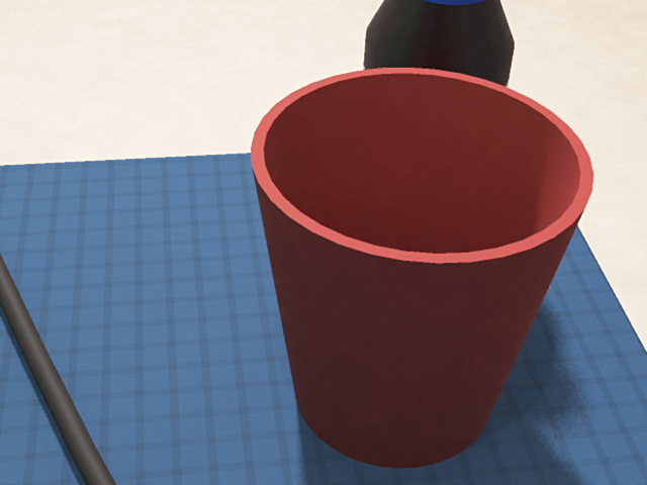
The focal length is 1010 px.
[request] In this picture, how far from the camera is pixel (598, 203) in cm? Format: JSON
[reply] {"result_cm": 177.5}
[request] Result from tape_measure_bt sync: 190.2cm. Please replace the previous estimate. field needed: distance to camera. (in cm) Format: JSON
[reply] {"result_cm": 190.2}
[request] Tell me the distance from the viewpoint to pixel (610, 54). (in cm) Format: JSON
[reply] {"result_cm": 236.1}
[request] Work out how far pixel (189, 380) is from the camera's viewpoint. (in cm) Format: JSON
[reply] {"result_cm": 30.8}
